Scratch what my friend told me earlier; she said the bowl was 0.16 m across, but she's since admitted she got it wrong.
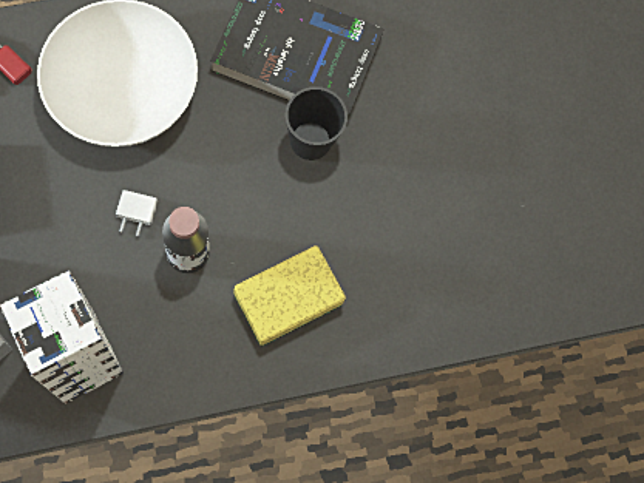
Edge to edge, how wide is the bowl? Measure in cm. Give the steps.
Distance ≈ 122.7 cm
Edge pixels: (37, 73), (196, 73)
Apparent size = 196 - 37 = 159 px
Focal length ≈ 1070 px
True size = distance · apparent size / focal length = 122.7 · 159 / 1070 = 18.2 cm
